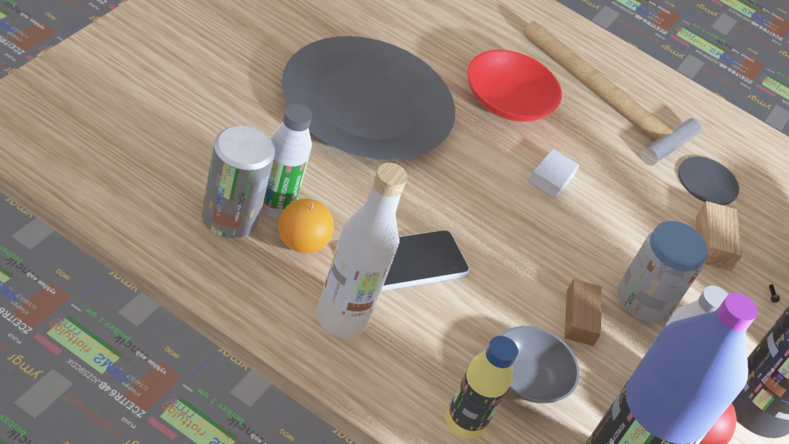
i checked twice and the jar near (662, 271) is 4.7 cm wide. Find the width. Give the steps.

Physical size = 4.7 cm (given)
Answer: 4.7 cm
